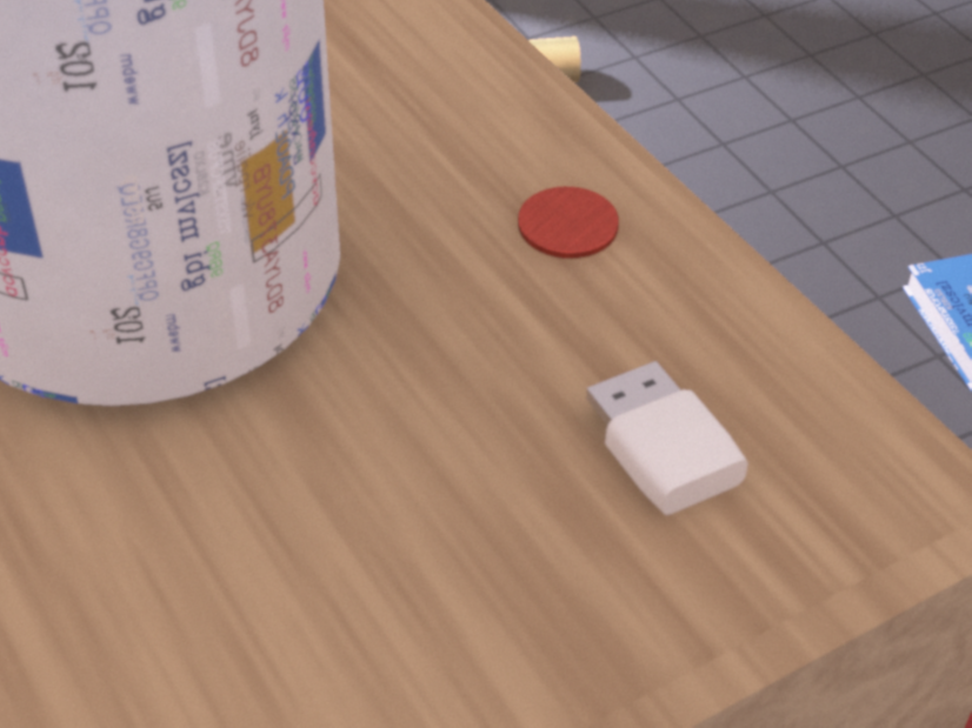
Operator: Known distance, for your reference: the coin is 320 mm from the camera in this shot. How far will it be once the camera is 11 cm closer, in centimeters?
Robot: 21 cm
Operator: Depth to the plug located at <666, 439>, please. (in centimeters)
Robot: 27.4 cm
